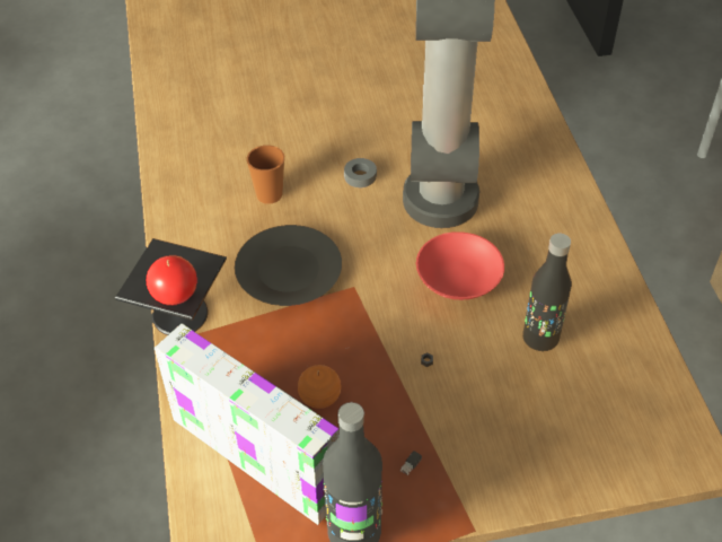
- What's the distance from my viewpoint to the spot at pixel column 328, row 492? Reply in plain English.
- The camera sees the spot at pixel column 328, row 492 at a depth of 4.4 ft.
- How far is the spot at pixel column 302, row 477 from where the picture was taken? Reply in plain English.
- The z-distance from the camera to the spot at pixel column 302, row 477 is 4.6 ft.
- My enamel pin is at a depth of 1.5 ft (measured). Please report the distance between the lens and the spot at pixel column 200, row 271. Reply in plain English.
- The camera sees the spot at pixel column 200, row 271 at a depth of 5.4 ft.
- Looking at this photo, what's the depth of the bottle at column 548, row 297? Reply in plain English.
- Seen from the camera, the bottle at column 548, row 297 lies at a depth of 5.1 ft.
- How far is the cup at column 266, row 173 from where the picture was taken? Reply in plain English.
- The distance between the lens and the cup at column 266, row 173 is 5.9 ft.
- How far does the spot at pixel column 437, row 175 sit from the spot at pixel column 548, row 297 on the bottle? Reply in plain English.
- The vector from the spot at pixel column 548, row 297 on the bottle to the spot at pixel column 437, row 175 has a length of 1.1 ft.
